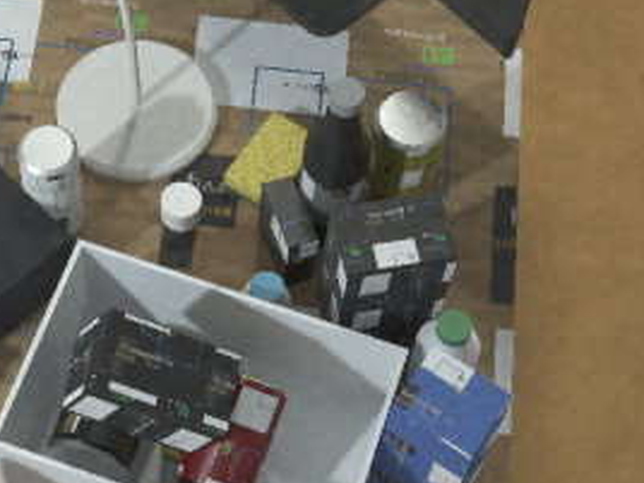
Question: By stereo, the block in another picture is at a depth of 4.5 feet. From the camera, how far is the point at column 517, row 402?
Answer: 7.9 feet.

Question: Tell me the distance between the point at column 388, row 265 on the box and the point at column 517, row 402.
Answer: 3.2 feet.

